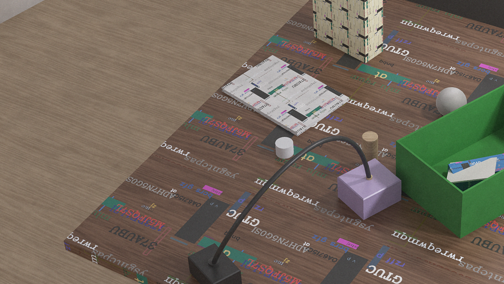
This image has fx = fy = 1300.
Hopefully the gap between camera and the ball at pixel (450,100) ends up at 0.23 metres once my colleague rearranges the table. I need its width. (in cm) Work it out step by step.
Distance ≈ 280.5 cm
Opposite edges: (436, 106), (462, 92)
Size in pixels = √((462 - 436)² + (106 - 92)²) = 30 px
Physical size = distance · size in pixels / focal length = 280.5 · 30 / 1300 = 6.5 cm
